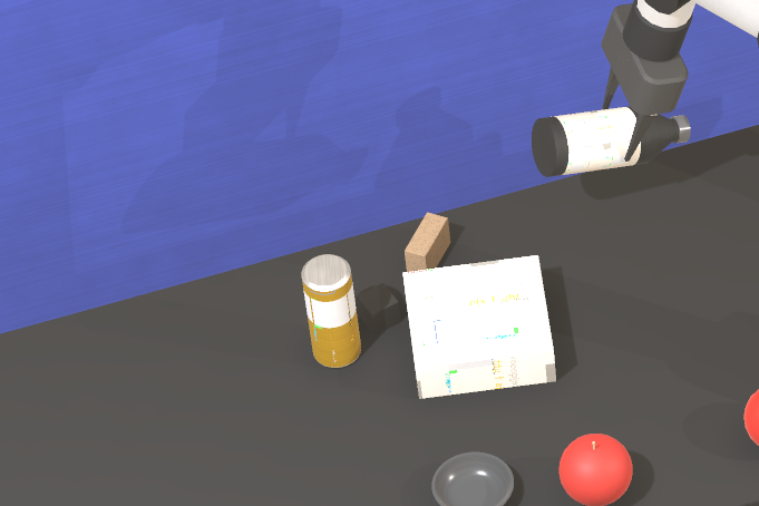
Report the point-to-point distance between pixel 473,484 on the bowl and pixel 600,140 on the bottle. approx. 0.41 metres
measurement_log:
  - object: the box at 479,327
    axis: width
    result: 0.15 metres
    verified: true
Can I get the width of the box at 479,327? 0.15 metres
